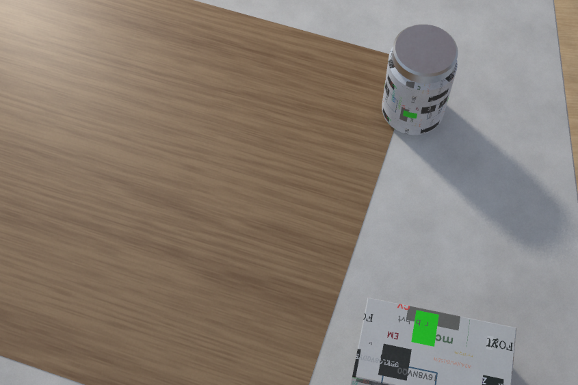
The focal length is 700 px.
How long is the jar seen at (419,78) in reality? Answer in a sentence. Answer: The span of the jar seen at (419,78) along its longest direction is 11.4 cm.
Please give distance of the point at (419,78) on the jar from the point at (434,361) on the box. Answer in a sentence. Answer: A string stretched from the point at (419,78) on the jar to the point at (434,361) on the box would measure 25 cm.
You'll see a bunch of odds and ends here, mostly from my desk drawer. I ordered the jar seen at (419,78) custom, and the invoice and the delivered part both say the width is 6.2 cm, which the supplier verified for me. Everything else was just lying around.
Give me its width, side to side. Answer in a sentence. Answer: Edge to edge, the jar seen at (419,78) spans 6.2 cm.
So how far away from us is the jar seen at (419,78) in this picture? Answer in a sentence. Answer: The range from the camera to the jar seen at (419,78) is 63.8 cm.
